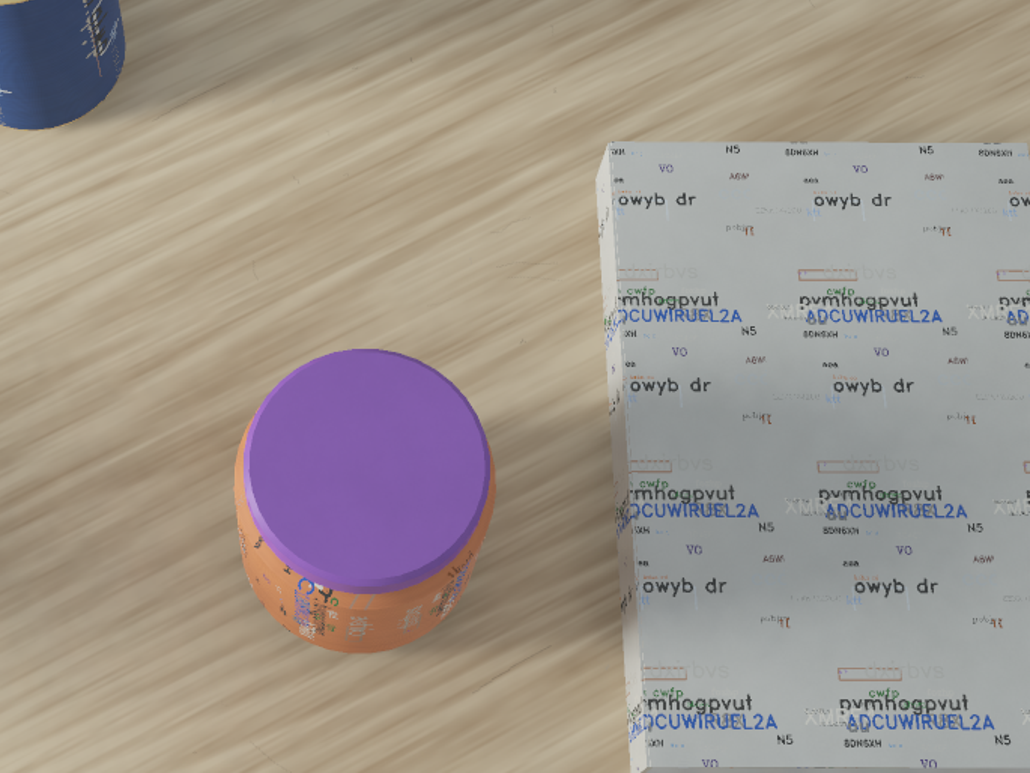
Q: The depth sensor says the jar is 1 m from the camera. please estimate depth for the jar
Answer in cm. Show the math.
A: Distance from the camera ≈ 100.0 cm (as stated)
No estimate is needed, so the answer is 100.0 cm.
